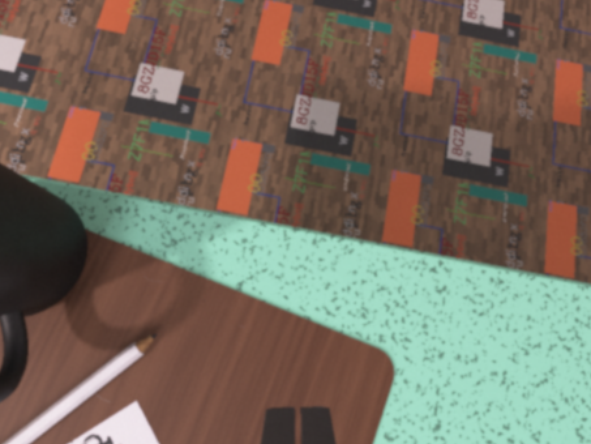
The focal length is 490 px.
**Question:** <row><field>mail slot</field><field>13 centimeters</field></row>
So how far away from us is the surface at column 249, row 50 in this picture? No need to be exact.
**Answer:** approximately 109 centimeters

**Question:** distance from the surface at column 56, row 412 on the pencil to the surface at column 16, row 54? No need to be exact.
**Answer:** approximately 105 centimeters

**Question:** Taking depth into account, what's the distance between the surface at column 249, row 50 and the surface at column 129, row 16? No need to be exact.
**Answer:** approximately 28 centimeters

